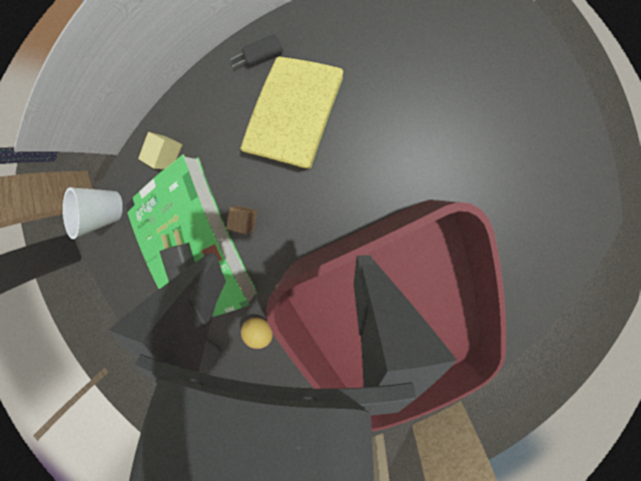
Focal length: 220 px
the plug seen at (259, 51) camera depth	18.6 cm
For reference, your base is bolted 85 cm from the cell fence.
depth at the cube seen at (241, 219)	21.9 cm
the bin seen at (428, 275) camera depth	23.9 cm
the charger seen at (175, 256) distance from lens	20.3 cm
